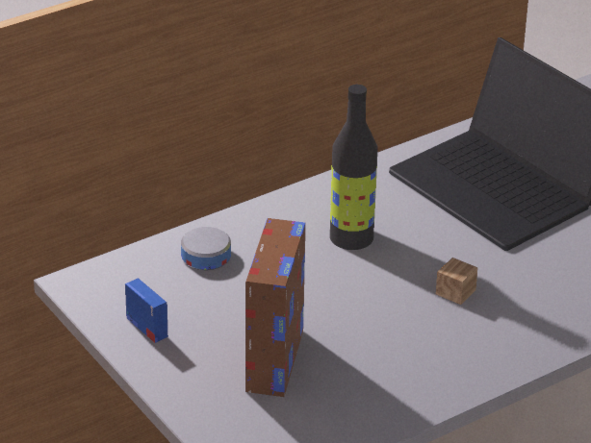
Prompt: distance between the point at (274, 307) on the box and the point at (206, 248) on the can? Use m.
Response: 0.38

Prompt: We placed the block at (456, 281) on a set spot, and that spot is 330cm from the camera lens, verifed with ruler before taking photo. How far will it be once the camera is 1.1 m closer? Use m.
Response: 2.2

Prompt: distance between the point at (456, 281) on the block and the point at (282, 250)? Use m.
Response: 0.38

